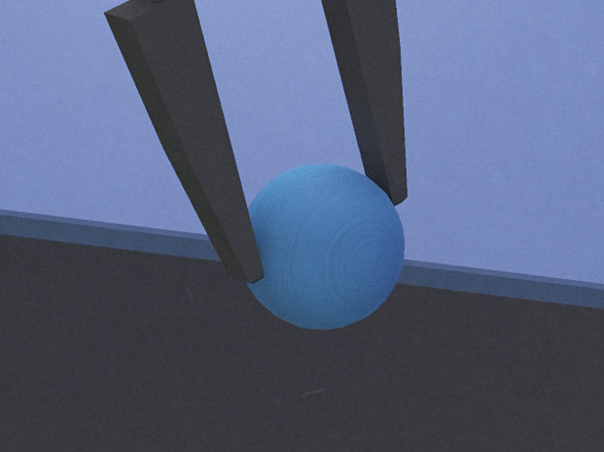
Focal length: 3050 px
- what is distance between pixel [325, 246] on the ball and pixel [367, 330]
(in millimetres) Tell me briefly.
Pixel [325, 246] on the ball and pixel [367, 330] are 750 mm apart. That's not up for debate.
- It comes to 750 mm.
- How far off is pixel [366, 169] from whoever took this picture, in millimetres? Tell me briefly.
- 1061 mm.
